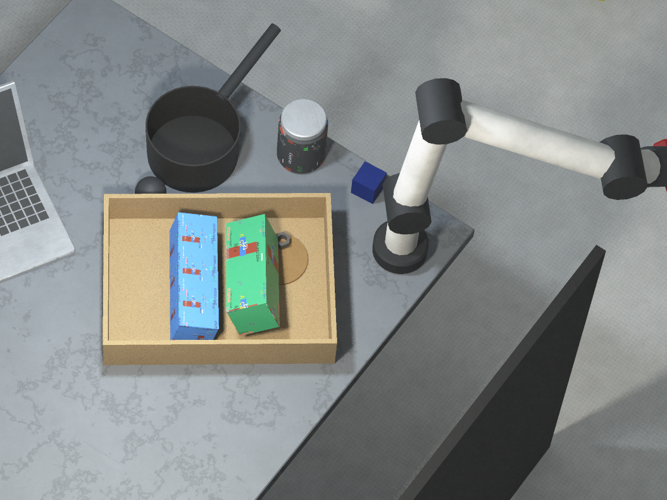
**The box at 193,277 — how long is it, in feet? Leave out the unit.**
0.8

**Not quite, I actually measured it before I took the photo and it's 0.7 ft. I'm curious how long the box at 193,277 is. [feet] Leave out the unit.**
0.7

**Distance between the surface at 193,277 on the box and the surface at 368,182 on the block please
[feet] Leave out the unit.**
1.1

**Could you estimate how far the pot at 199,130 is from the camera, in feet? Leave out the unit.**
14.6

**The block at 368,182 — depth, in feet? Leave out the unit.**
14.3

